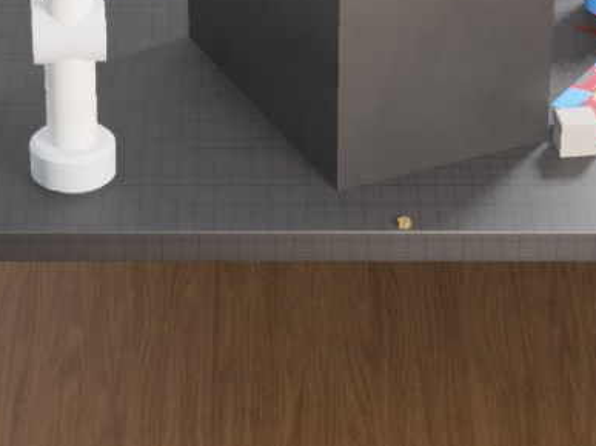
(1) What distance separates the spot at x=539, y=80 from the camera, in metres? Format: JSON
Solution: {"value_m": 2.67}
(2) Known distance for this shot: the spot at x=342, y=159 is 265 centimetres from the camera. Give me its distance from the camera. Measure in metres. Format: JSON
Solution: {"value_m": 2.65}
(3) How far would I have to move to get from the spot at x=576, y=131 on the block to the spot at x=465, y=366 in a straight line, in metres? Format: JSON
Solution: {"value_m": 0.97}
